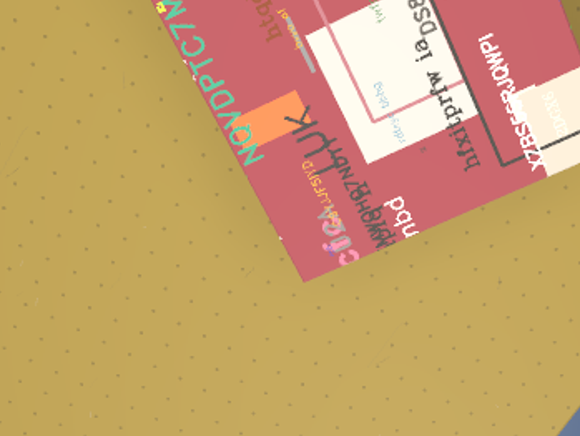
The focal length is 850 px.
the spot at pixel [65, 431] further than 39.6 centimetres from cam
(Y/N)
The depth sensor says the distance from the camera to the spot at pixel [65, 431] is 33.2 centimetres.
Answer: N.
